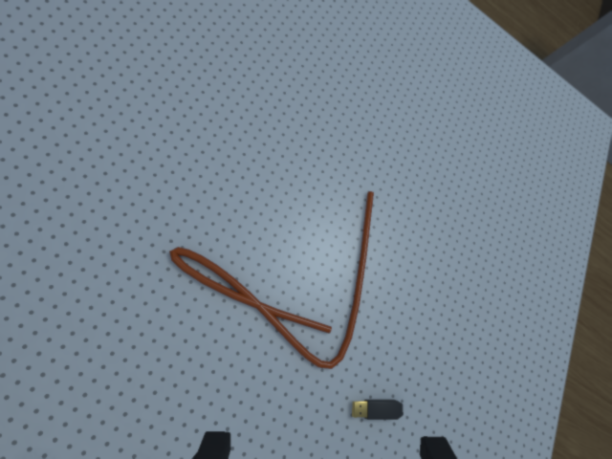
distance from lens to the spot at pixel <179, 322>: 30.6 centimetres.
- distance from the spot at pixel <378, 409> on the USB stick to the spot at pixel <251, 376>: 11.3 centimetres
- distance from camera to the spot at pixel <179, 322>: 30.6 centimetres
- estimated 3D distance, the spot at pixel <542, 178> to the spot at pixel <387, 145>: 22.3 centimetres
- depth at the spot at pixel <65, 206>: 29.8 centimetres
